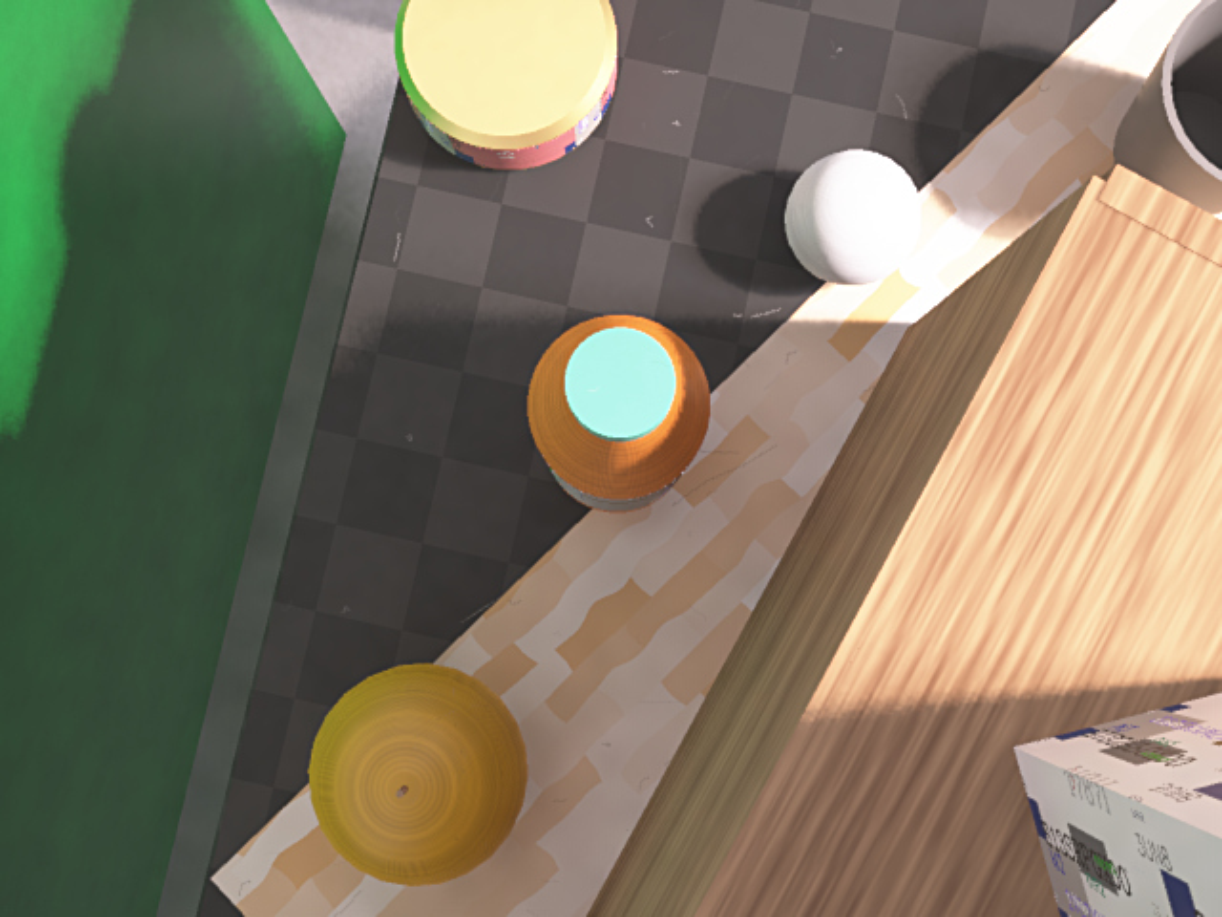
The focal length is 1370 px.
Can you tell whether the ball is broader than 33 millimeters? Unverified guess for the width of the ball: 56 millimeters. yes
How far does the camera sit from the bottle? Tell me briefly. Seen from the camera, the bottle lies at a depth of 369 millimeters.
